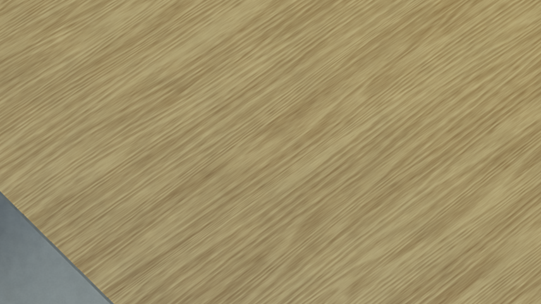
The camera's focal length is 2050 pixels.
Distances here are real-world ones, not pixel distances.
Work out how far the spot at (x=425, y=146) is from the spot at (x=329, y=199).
0.12 metres.
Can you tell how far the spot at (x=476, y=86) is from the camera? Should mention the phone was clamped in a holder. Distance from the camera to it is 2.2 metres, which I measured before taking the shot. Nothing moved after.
2.2 metres.
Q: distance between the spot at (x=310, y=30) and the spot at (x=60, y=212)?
0.36 metres.
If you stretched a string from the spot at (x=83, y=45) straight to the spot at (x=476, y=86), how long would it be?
0.42 metres.
